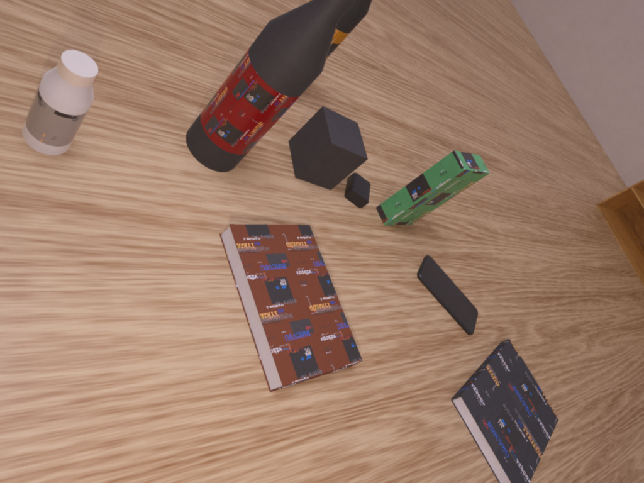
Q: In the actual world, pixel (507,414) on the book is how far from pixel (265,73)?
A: 61.7cm.
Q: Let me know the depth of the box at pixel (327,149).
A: 67.2cm.
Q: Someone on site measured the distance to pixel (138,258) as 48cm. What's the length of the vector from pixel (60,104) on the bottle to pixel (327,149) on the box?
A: 34.2cm.
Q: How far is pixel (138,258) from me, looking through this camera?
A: 48cm.
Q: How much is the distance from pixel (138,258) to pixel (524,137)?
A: 155.6cm.
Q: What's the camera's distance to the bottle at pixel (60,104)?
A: 42.1cm.
